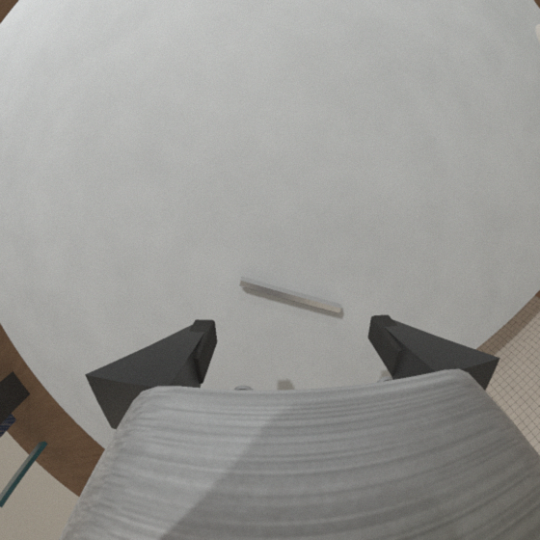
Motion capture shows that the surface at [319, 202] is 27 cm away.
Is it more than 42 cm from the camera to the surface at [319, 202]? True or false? False.
